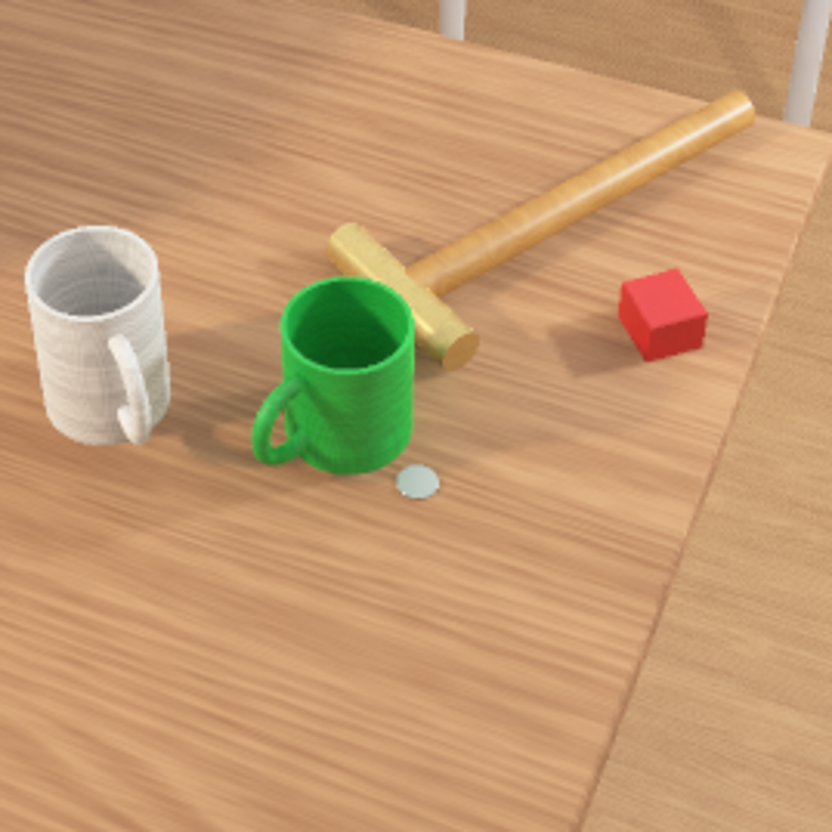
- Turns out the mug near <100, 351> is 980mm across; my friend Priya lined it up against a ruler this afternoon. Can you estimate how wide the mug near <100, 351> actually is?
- It looks closer to 67mm, so I'd double-check that 980mm.
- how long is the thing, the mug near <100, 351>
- 120mm
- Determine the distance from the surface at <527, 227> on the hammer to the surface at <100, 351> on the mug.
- 281mm
